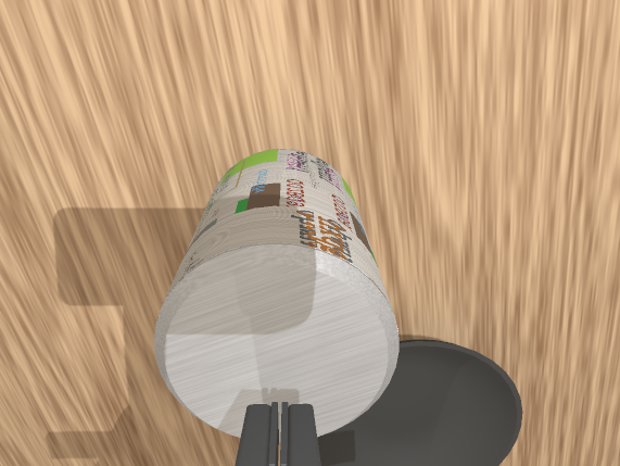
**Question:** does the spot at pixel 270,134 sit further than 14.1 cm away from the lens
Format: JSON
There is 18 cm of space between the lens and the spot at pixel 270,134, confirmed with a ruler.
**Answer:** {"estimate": true}

